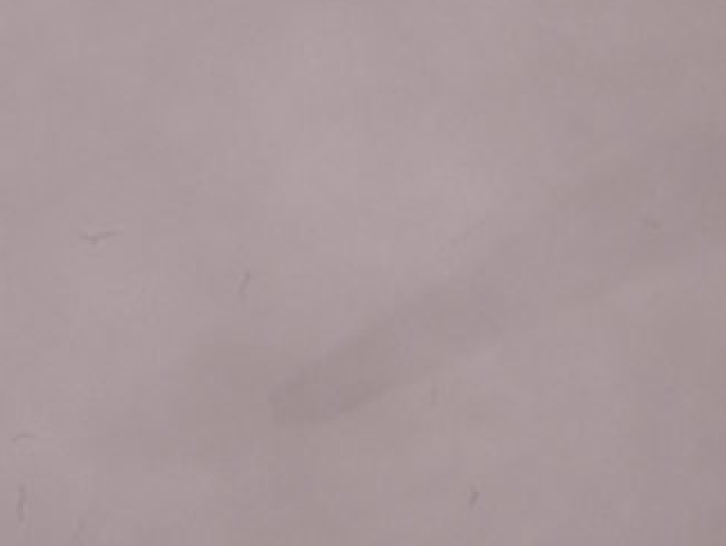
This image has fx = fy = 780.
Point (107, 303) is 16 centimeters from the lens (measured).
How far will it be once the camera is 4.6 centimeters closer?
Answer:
It works out to 11.4 centimeters.
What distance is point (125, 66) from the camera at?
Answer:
15.9 centimeters from the camera.
